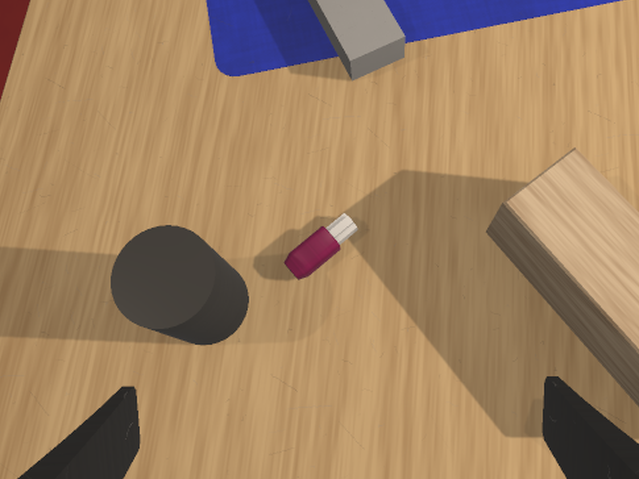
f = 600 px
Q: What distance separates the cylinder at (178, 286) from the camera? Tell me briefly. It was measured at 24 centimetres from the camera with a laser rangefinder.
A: The stated value is 24 centimetres.
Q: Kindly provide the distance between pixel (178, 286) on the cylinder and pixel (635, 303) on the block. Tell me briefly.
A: 18.1 centimetres
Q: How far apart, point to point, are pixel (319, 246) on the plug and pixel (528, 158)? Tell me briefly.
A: 11.8 centimetres
